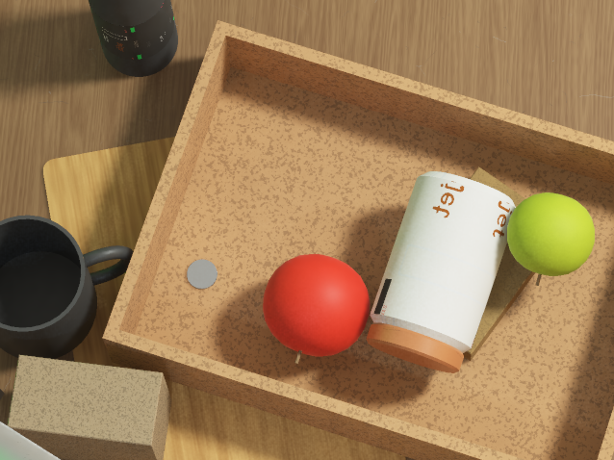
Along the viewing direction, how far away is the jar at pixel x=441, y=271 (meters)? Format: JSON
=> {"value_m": 2.19}
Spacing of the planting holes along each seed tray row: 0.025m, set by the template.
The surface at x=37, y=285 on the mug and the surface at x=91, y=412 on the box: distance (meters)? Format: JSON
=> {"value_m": 0.16}
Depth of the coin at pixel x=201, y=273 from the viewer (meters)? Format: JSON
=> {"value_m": 2.28}
